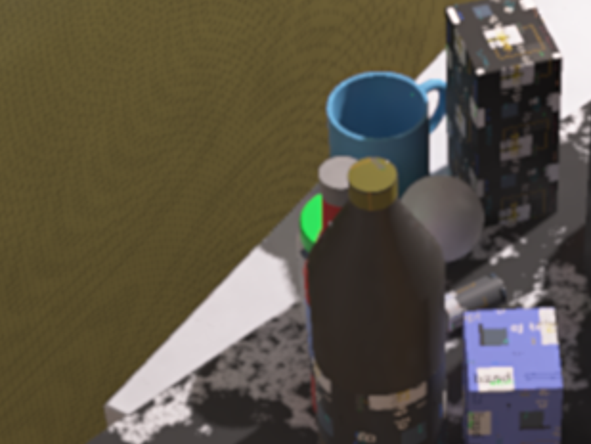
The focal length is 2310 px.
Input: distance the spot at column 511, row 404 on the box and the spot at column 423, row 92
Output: 0.35 metres
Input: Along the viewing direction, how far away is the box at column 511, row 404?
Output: 1.54 metres
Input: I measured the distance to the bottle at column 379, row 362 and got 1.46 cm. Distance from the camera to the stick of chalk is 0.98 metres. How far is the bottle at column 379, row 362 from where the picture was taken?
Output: About 1.46 metres, going by the photo. Is 1.46 cm a typo?
